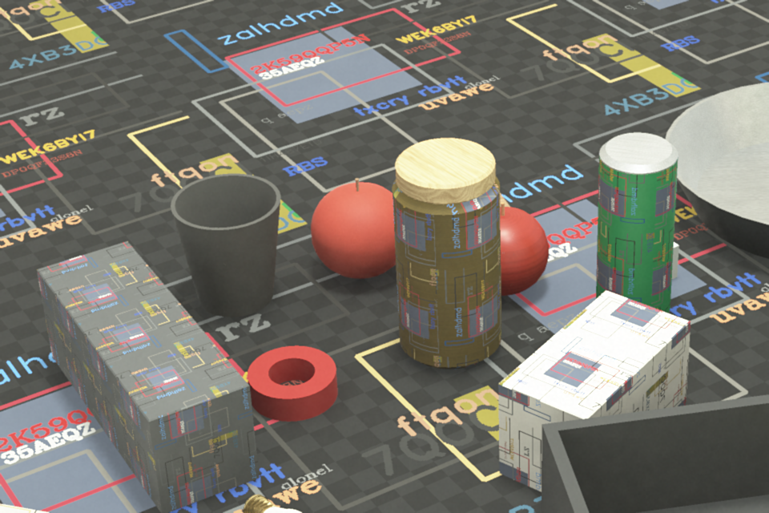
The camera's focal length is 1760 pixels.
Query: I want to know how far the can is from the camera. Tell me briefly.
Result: Roughly 1.2 meters from the viewpoint.
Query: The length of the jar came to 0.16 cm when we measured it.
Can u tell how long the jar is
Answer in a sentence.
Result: That 0.16 cm doesn't fit this picture. I'd estimate 0.16 meters.
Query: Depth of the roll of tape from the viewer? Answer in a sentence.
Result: It's roughly 1.17 meters from the lens.
